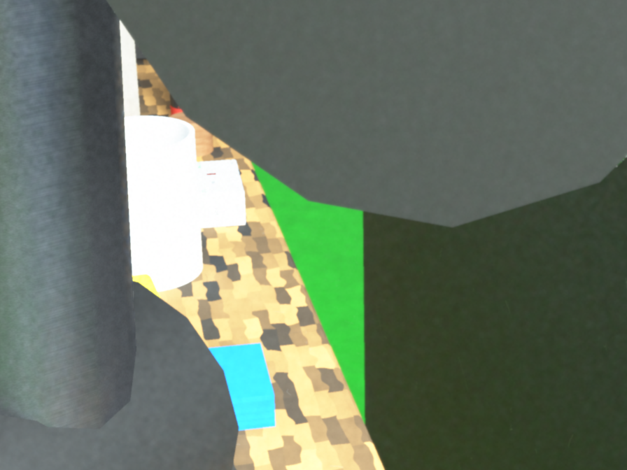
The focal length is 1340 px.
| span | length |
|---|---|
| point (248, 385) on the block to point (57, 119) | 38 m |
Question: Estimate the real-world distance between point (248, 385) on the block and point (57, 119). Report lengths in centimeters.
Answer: Roughly 38 cm. The 38 m figure must have the wrong number or unit.

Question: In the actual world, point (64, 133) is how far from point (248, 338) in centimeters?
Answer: About 46 cm

